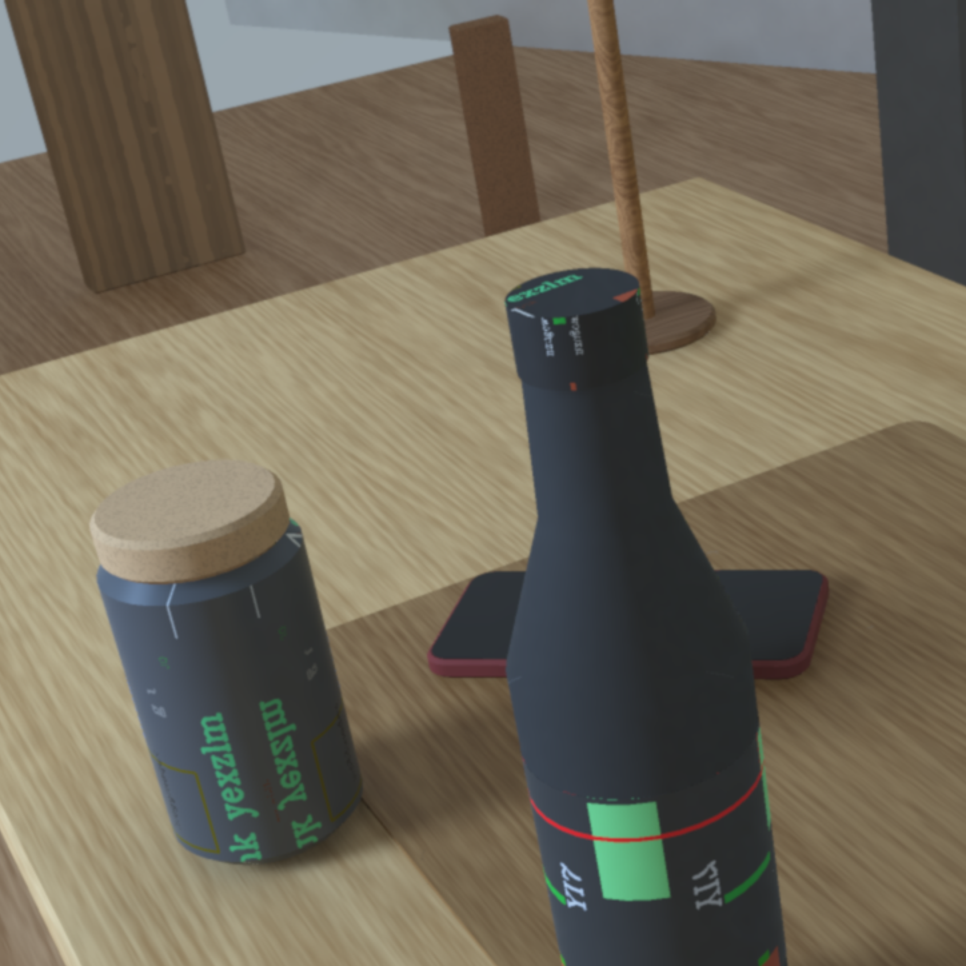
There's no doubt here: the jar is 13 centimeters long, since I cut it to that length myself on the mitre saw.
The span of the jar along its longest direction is 13 centimeters.
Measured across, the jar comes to 6 centimeters.
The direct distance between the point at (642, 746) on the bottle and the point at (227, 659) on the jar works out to 20 centimeters.
